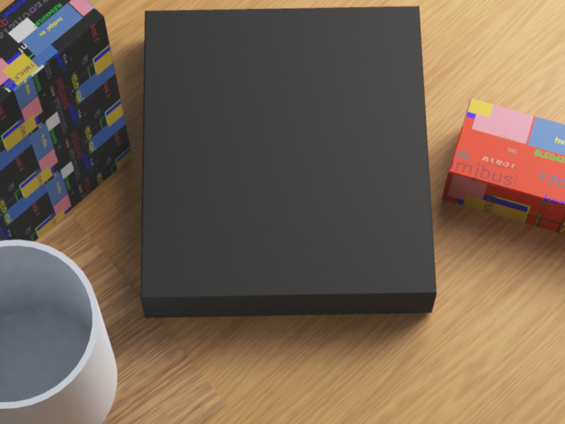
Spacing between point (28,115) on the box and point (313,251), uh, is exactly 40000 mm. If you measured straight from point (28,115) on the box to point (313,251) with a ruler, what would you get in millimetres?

Roughly 172 mm. The 40000 mm figure must have the wrong number or unit.

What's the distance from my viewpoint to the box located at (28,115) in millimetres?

765 mm.

